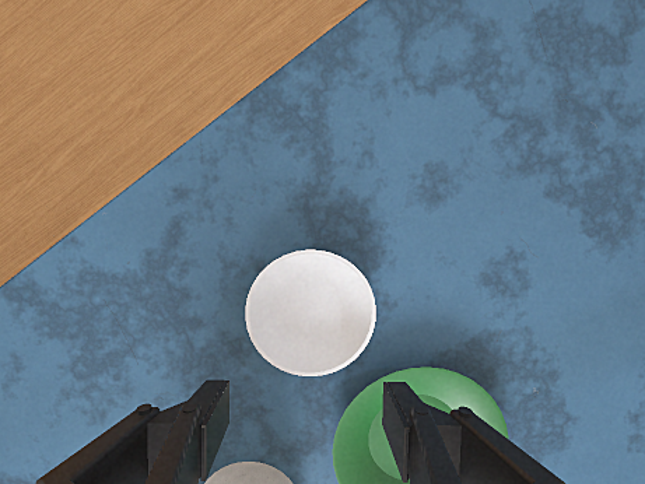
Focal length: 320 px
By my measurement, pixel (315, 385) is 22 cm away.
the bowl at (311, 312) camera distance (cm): 21.1
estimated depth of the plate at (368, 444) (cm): 22.3
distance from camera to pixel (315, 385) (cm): 22
